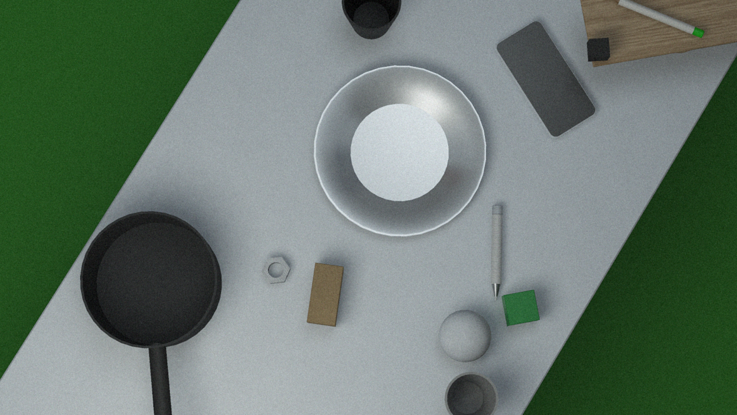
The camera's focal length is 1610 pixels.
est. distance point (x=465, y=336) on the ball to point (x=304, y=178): 30 cm
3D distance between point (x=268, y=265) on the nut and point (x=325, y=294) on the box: 9 cm
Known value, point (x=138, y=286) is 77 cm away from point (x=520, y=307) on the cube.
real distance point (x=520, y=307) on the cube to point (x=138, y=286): 77 cm
